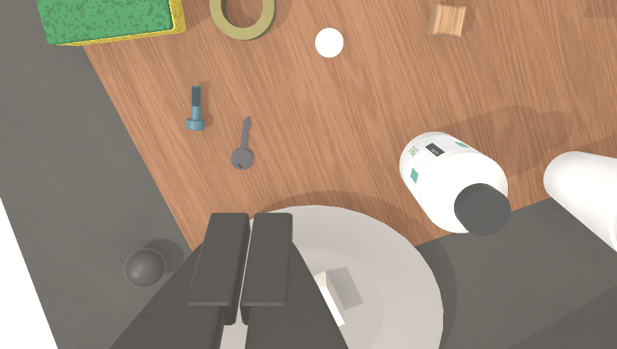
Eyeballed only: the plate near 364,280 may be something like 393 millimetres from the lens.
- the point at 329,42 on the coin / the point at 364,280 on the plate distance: 217 millimetres
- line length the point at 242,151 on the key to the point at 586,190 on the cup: 267 millimetres
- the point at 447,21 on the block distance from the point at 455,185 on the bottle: 131 millimetres
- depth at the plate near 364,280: 391 millimetres
